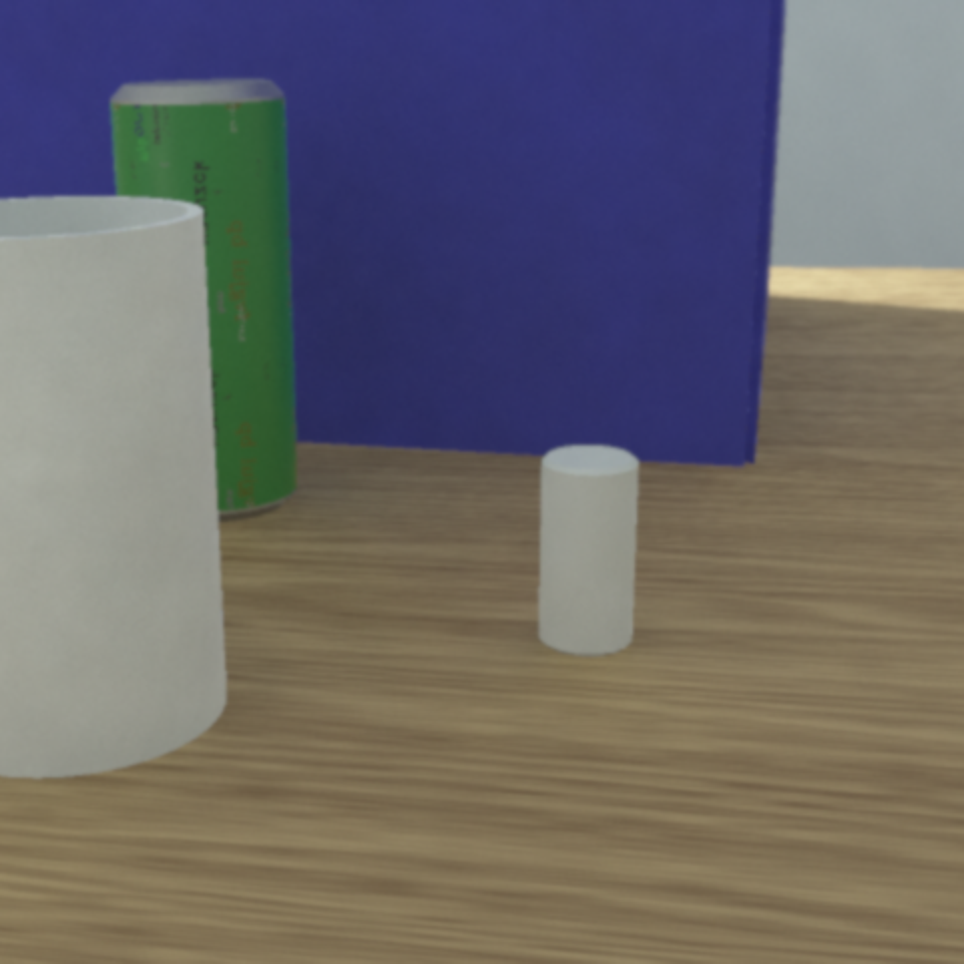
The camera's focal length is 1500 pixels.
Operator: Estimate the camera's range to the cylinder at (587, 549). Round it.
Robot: The camera is 36 cm from the cylinder at (587, 549).
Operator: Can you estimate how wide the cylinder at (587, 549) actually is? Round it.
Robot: 2 cm or so.
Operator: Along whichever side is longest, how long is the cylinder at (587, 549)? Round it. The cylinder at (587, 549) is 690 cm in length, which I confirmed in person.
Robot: I think there's been a mix-up: it looks like 5 cm, not 690 cm.
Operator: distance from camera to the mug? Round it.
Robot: 30 cm.
